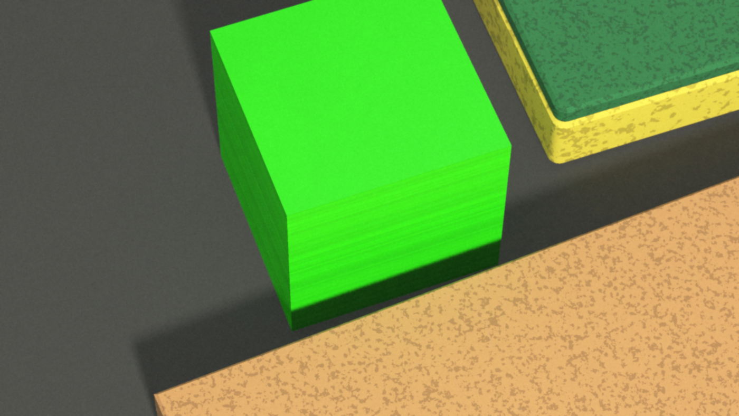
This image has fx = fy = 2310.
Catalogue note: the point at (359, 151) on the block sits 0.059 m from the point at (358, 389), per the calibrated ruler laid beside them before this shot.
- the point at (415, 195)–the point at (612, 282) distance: 0.057 m
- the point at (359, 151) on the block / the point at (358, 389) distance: 0.059 m
